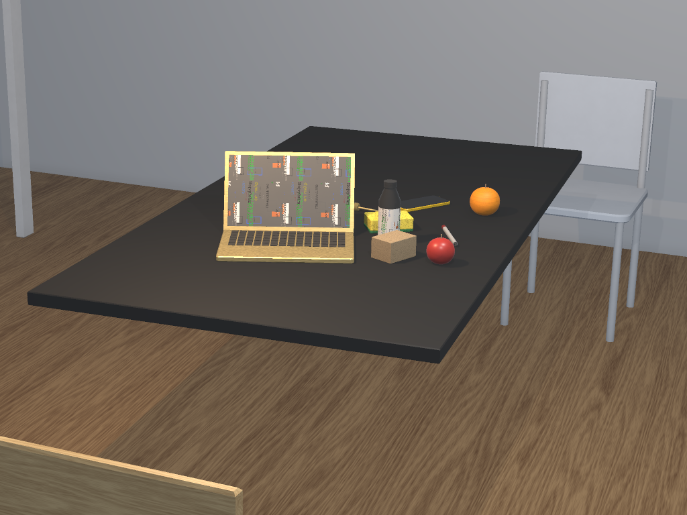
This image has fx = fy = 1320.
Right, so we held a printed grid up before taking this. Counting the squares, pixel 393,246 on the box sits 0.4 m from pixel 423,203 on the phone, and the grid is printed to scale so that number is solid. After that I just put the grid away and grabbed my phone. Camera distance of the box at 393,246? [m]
In camera coordinates, the box at 393,246 has a depth of 2.47 m.
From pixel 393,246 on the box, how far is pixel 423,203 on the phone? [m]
The 3D distance between pixel 393,246 on the box and pixel 423,203 on the phone comes to 0.4 m.
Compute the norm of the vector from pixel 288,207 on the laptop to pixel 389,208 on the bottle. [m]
In the real scene, pixel 288,207 on the laptop and pixel 389,208 on the bottle are separated by 0.21 m, point to point.
